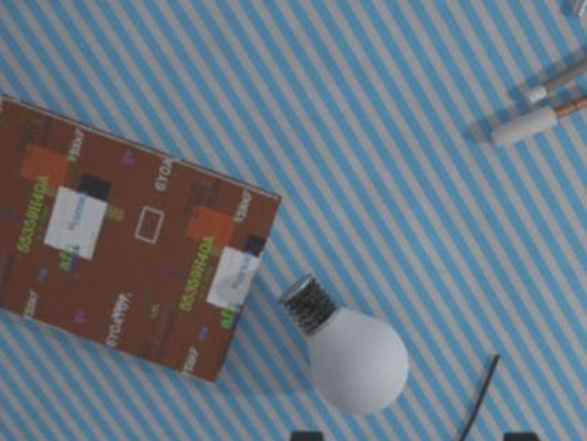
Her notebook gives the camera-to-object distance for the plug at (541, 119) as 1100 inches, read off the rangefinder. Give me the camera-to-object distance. Roughly 13 inches. The 1100 inches figure must have the wrong number or unit.
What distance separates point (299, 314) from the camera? approximately 13.1 inches
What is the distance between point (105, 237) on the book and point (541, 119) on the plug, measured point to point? approximately 10.1 inches
